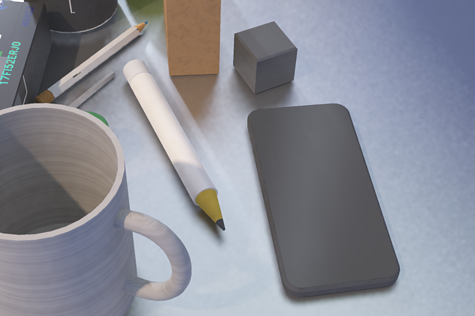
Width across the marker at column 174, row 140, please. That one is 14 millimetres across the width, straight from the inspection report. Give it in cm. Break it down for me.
True size ≈ 1.4 cm (from the question)
So the width is 1.4 cm.
